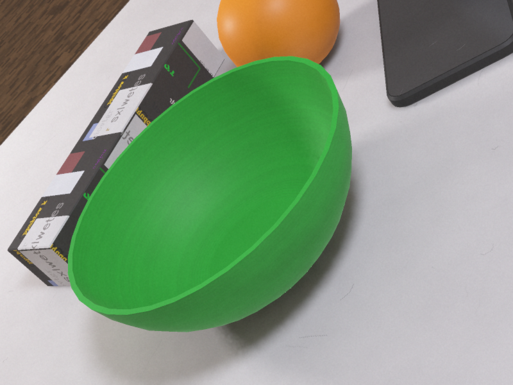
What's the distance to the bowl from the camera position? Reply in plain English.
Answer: 58.4 cm from the camera.
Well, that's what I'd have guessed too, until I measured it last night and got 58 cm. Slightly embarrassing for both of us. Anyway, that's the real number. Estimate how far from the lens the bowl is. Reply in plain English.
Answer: The depth is 58 cm.
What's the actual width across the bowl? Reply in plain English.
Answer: 14.9 cm wide.
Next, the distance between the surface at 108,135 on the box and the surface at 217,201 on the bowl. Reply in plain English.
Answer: I get 11.3 cm.
